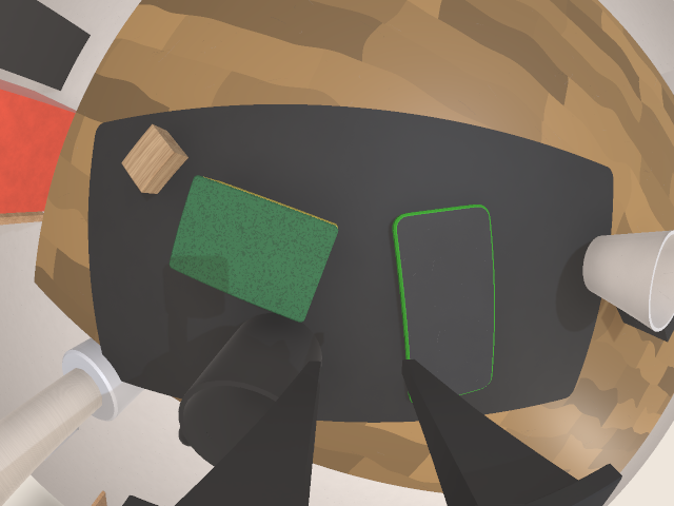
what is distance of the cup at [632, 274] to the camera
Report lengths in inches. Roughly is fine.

6 inches

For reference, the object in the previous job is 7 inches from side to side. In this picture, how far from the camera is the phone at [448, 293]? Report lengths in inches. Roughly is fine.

8 inches

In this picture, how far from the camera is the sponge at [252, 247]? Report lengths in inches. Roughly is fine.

7 inches

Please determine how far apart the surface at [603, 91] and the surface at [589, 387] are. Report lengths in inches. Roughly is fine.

14 inches

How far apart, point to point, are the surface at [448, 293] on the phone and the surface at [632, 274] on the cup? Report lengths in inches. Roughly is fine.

6 inches

